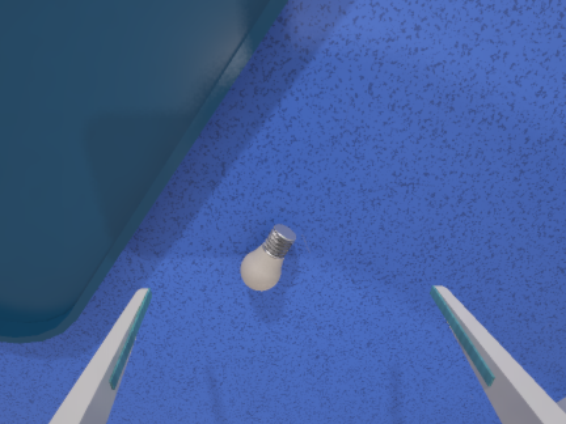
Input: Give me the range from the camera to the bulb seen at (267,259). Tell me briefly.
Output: The distance between the lens and the bulb seen at (267,259) is 6 inches.
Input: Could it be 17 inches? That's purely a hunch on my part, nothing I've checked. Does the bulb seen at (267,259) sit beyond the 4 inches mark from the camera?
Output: yes
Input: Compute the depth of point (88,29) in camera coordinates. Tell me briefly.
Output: The distance from the camera to point (88,29) is 5 inches.
